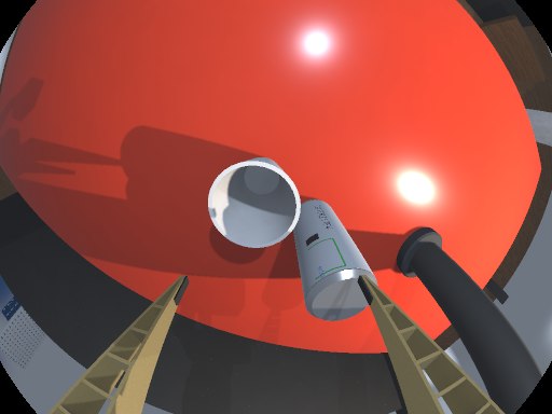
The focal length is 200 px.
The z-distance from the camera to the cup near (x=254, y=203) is 20.4 cm.
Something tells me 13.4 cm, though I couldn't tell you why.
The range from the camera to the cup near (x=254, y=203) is 20.4 cm.
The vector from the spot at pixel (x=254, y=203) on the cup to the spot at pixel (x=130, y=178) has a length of 18.2 cm.
